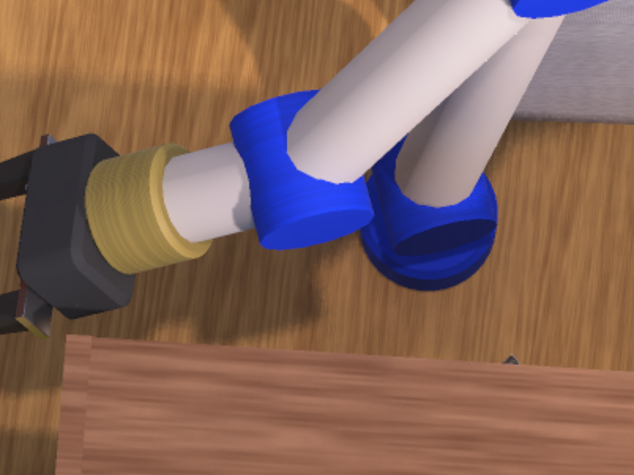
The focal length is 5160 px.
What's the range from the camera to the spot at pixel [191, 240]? 2.66 m
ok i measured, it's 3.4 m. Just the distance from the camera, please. 3.4 m
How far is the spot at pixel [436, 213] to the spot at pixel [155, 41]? 0.31 m
